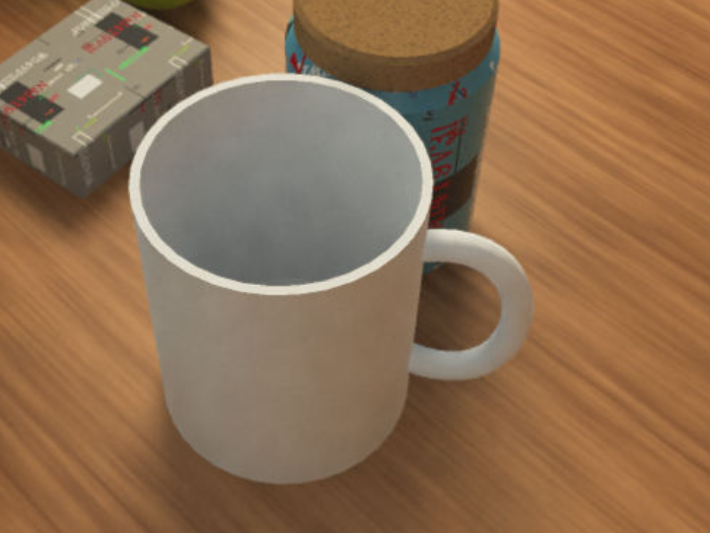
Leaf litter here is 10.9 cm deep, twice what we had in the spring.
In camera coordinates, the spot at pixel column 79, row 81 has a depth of 47.4 cm.
